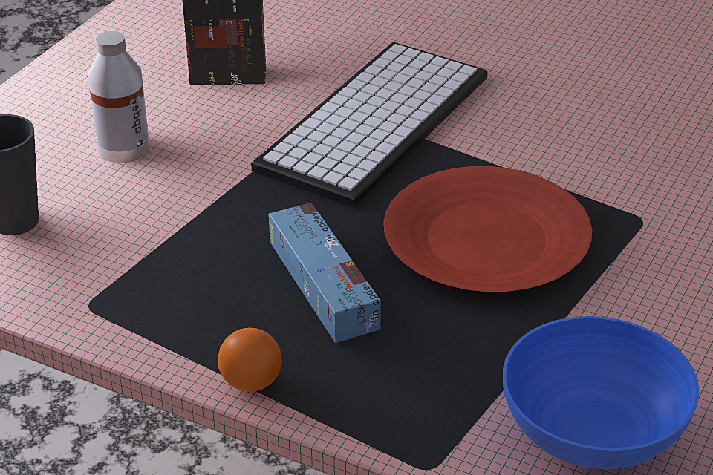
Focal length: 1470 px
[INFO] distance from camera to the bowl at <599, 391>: 1.3 m
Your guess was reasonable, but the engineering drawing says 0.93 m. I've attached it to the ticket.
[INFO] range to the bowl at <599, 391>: 0.93 m
